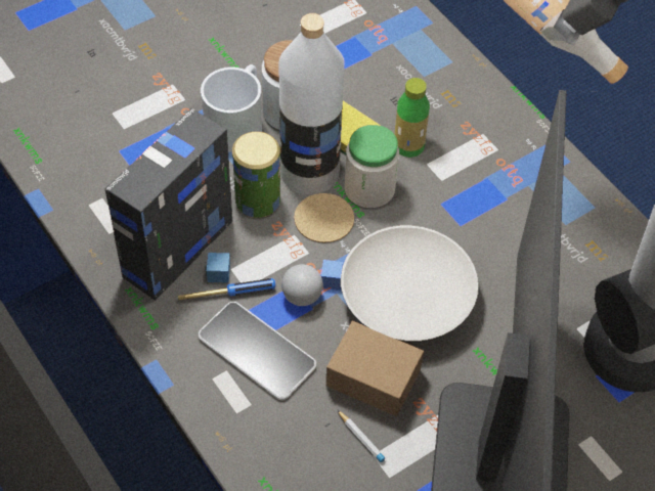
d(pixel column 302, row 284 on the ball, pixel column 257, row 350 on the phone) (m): 0.11
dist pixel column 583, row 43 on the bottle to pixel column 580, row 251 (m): 0.35
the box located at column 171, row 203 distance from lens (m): 1.66
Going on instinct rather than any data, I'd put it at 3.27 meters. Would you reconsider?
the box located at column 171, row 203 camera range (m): 1.66
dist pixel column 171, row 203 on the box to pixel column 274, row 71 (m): 0.31
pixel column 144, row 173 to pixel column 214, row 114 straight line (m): 0.26
